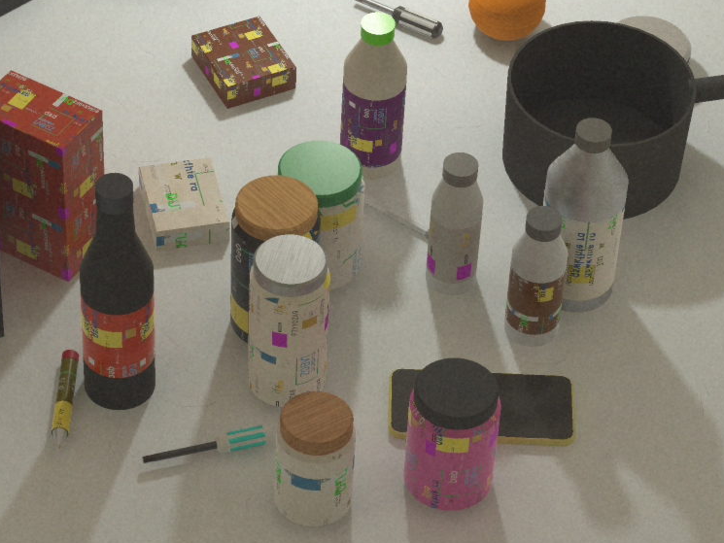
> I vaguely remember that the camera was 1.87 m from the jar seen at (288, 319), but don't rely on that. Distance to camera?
2.27 m.
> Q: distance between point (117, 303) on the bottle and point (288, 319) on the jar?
0.14 m.
